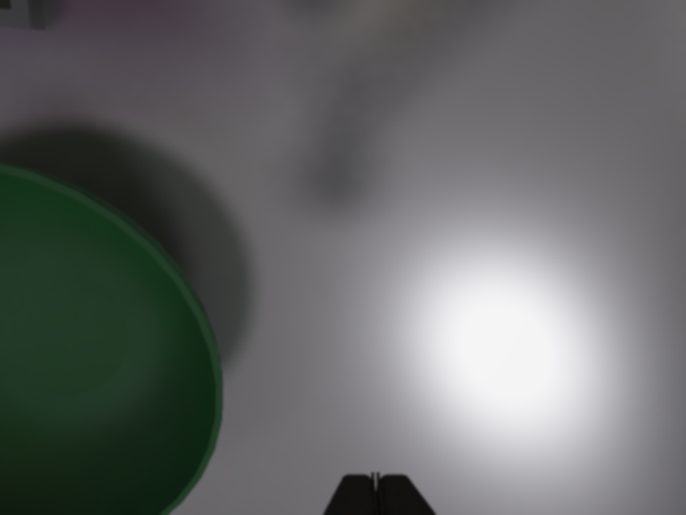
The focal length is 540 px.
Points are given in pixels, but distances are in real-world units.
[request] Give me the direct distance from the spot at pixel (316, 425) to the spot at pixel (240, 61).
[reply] about 18.9 centimetres
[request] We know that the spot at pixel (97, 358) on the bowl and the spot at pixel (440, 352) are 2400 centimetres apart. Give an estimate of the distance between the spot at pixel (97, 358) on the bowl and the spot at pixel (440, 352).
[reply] 2400 centimetres can't be right. It looks like about 17.4 centimetres.
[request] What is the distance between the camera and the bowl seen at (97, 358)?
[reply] about 27.2 centimetres
